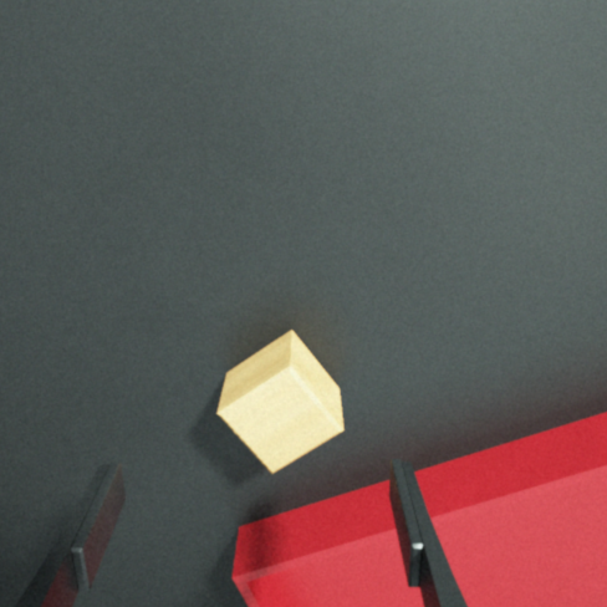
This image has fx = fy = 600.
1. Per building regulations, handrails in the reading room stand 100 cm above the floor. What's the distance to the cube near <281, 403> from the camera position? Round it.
17 cm
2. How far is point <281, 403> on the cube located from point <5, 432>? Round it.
10 cm
